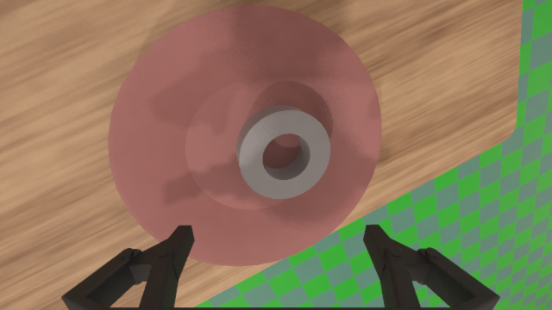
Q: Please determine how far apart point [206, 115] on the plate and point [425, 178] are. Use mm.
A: Around 203 millimetres
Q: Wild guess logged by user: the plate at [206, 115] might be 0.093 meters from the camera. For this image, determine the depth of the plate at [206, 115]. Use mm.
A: Around 152 millimetres
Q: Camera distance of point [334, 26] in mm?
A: Around 156 millimetres
